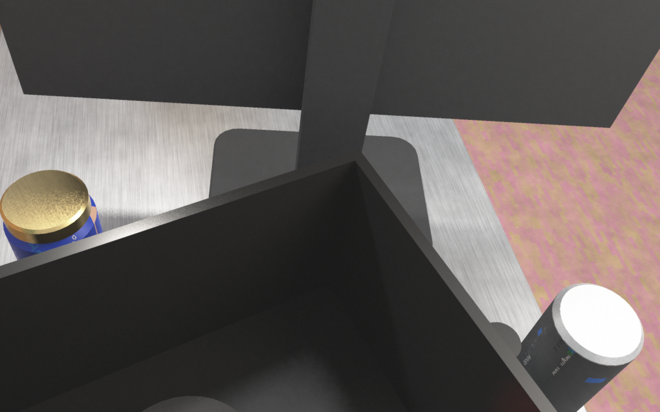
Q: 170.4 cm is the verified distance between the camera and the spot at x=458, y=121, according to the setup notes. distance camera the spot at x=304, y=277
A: Around 45.9 cm
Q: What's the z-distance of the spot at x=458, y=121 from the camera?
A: 170.4 cm
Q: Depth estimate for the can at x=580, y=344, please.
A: Around 36.4 cm
